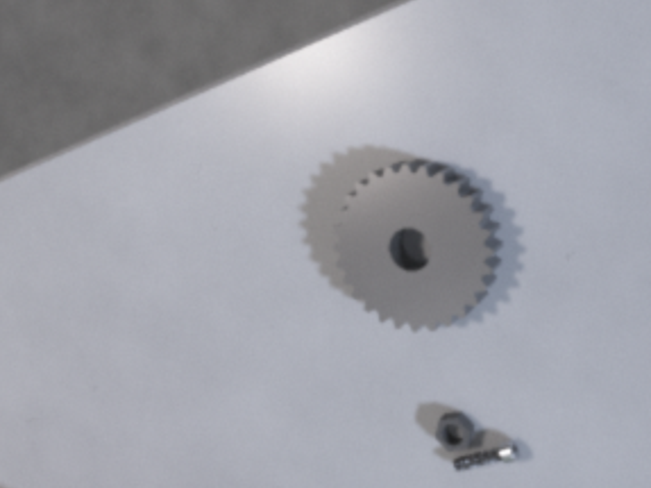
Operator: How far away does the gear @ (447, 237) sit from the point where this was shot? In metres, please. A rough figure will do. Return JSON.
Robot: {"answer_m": 0.23}
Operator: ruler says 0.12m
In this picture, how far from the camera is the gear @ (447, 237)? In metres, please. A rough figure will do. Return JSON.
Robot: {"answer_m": 0.12}
